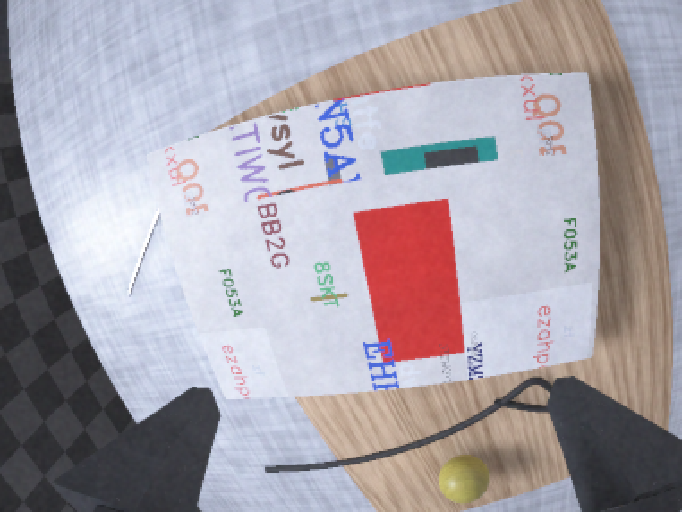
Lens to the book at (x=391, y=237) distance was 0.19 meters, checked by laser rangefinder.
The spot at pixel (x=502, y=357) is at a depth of 0.201 meters.
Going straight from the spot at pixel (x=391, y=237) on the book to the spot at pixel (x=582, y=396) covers 0.123 meters.
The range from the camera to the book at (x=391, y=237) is 0.19 meters.
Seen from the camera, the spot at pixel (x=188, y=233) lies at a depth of 0.208 meters.
